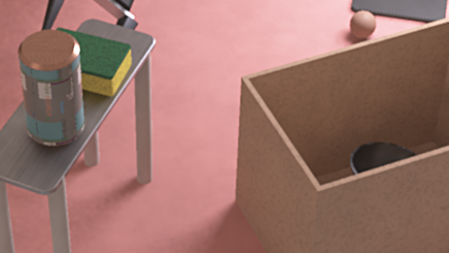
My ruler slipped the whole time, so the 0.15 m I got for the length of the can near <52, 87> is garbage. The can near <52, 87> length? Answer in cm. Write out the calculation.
Depth ≈ 141.1 cm
Opposite edges: (47, 30), (55, 145)
Size in the image = √((55 − 47)² + (145 − 30)²) = 115 px
Focal length ≈ 1280 px
Physical size = depth × size in the image ÷ focal length = 141.1 × 115 ÷ 1280 = 12.7 cm
